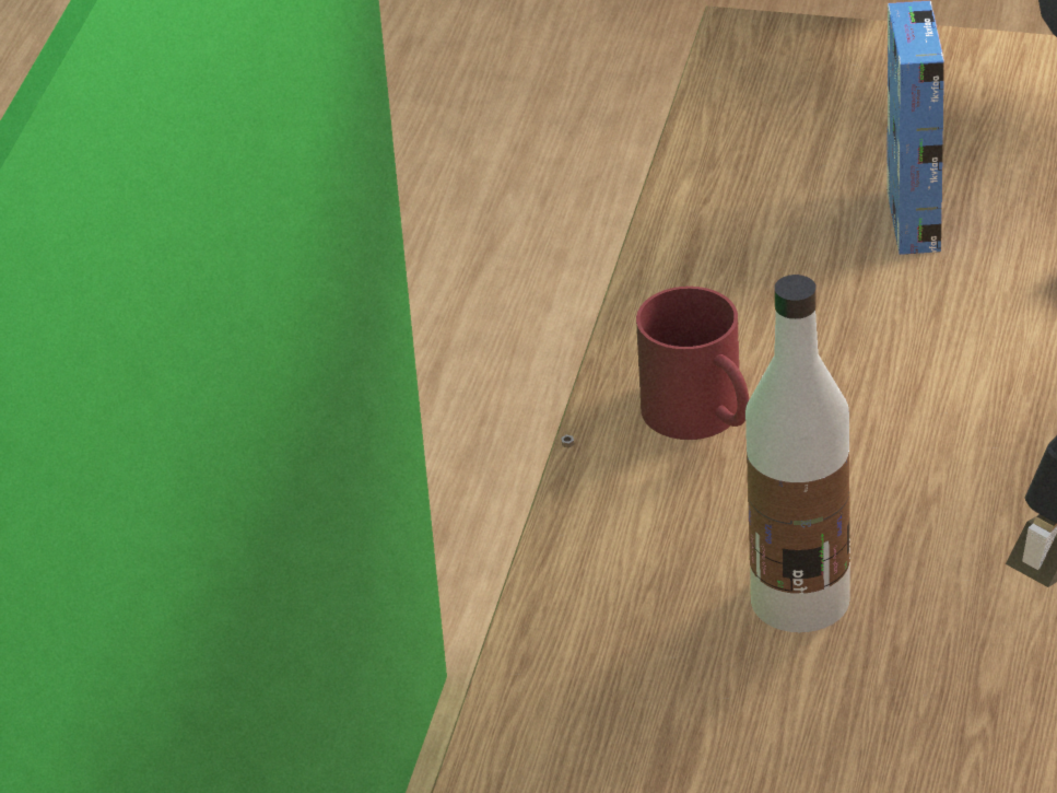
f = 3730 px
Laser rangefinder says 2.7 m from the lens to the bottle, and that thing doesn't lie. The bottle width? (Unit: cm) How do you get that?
Distance from the camera = 270.0 cm, as given
Opposite edges: (747, 453), (848, 452)
Apparent size = √((848 − 747)² + (453 − 452)²) = 101 px
Actual size = distance from the camera × apparent size / focal length = 270.0 × 101 / 3730 = 7.3 cm
